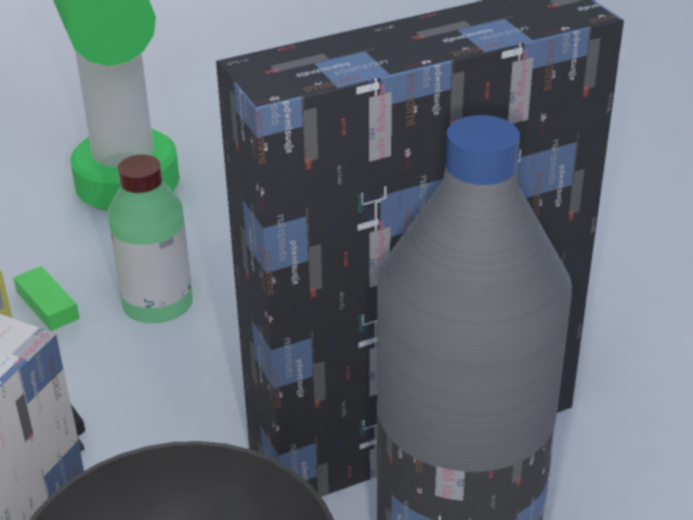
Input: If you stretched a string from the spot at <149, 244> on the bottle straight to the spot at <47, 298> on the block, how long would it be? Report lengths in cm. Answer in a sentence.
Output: The distance is about 10.3 cm.
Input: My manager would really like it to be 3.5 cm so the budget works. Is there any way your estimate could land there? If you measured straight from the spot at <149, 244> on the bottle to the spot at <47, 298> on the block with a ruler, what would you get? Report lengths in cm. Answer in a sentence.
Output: It comes to 10.3 cm.
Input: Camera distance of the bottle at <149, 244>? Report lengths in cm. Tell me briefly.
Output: Roughly 85.7 cm from the viewpoint.
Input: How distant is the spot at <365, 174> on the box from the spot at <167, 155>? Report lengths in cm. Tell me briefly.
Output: About 42.1 cm, straight-line.
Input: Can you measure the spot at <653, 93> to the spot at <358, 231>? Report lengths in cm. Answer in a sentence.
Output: My estimate is 60 cm.
